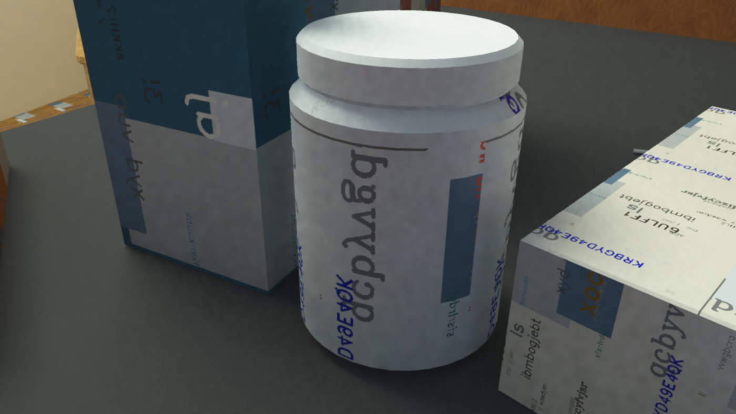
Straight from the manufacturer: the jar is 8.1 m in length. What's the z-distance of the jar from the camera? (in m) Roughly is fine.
0.18 m
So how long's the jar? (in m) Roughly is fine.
I think there's been a mix-up: it looks like 0.13 m, not 8.1 m.
